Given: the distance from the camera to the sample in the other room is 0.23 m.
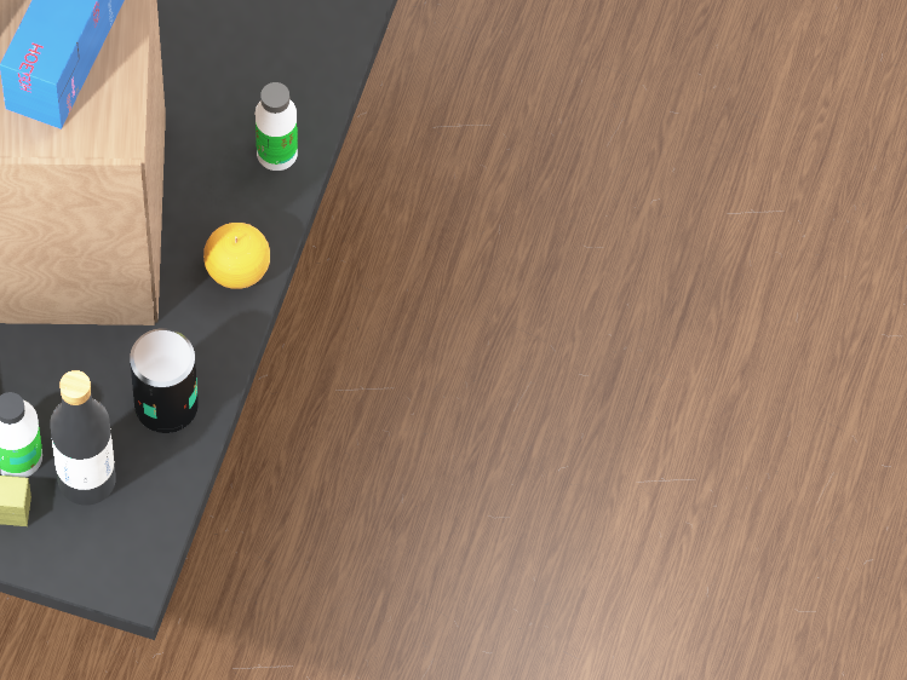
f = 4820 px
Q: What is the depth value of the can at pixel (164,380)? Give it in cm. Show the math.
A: Physical size ≈ 6.4 cm
Endpoints: (132, 384), (195, 377)
Apparent size = √((195 − 132)² + (384 − 377)²) = 63 px
Distance = focal length × physical size / apparent size = 4820 × 6.4 / 63 = 489.7 cm
